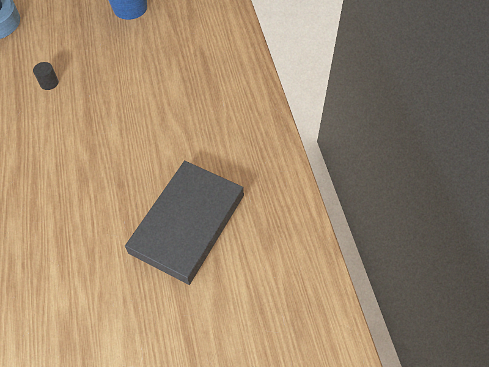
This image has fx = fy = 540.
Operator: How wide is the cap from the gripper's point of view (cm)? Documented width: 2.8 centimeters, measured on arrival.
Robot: 2.8 centimeters.
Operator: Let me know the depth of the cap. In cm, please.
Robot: 80.3 centimeters.
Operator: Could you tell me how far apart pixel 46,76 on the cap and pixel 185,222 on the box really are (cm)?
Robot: 33 centimeters.
